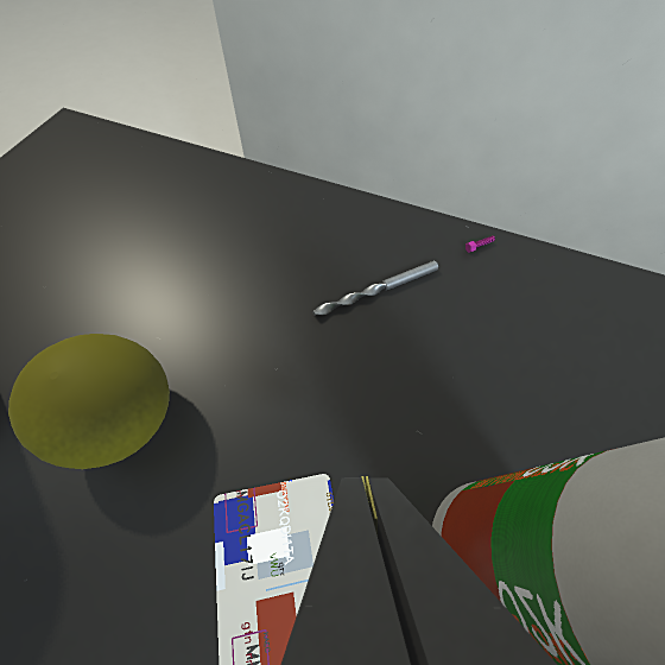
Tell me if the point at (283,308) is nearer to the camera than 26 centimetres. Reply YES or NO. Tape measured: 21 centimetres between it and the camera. YES.
